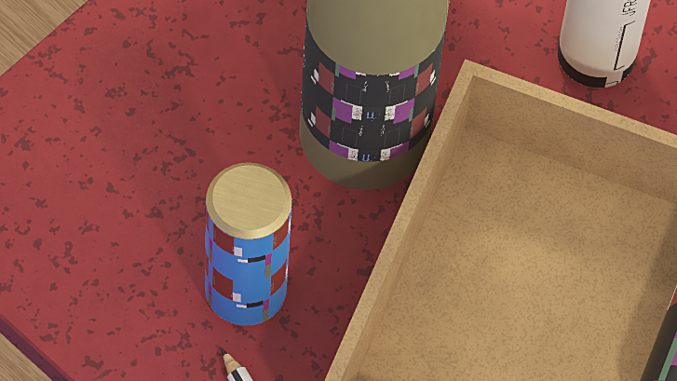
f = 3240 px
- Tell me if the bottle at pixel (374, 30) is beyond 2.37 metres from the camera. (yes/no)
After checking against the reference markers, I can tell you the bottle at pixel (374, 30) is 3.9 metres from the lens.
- Yes
